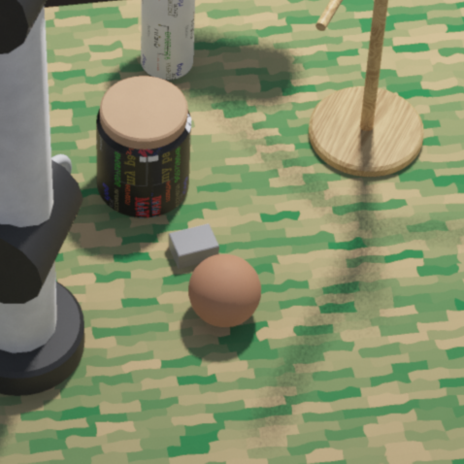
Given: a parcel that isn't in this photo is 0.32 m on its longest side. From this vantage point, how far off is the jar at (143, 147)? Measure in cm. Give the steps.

Physical size: about 13.6 cm
Opposite edges: (143, 77), (143, 217)
Apparent size = 217 - 77 = 140 px
Focal length: about 2370 px
Distance = focal length * physical size / apparent size = 2370 * 13.6 / 140 = 230.2 cm
